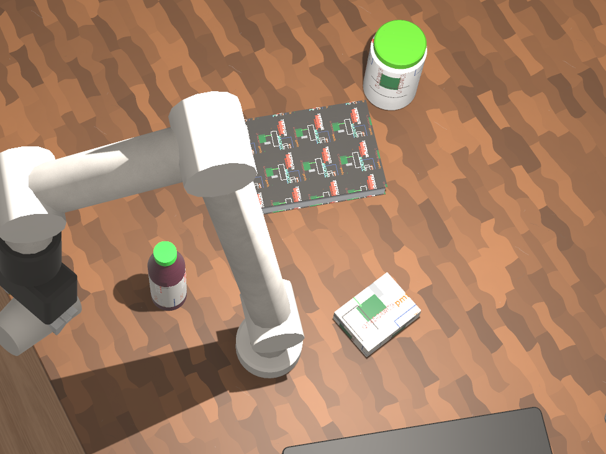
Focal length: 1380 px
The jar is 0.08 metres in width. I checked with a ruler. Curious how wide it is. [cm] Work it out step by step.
Real size = 8.0 cm, as given
There's nothing to calculate: the width is 8.0 cm.
